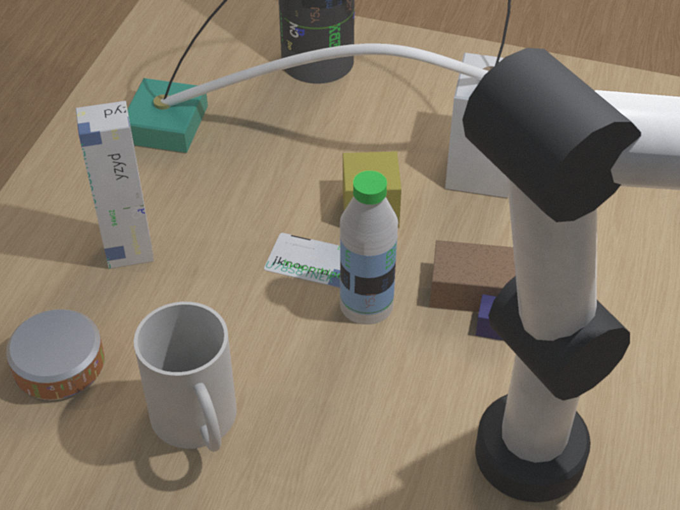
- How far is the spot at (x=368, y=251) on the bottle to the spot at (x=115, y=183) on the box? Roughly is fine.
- approx. 10 in
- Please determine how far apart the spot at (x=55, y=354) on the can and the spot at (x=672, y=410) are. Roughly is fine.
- approx. 22 in
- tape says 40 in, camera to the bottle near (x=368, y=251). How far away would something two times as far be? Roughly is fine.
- 80 in
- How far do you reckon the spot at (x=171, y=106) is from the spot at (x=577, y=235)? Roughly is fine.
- approx. 26 in
